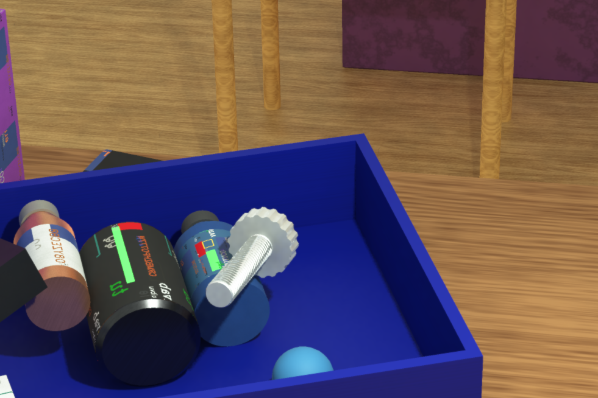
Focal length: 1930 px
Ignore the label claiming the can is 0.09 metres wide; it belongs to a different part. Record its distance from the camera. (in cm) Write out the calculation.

True size ≈ 7.2 cm
Opposite edges: (87, 316), (187, 291)
Size in the image = √((187 - 87)² + (316 - 291)²) = 103 px
Distance = focal length · true size / size in the image = 1930 · 7.2 / 103 = 134.9 cm
